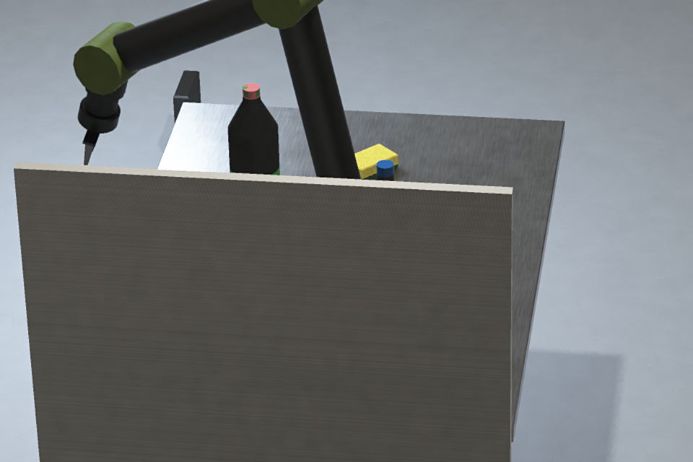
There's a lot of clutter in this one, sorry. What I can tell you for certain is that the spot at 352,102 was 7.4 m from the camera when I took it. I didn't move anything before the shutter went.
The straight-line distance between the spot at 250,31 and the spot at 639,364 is 1.7 m.
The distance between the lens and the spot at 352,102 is 7.4 m.
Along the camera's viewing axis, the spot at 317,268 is 4.7 m out.
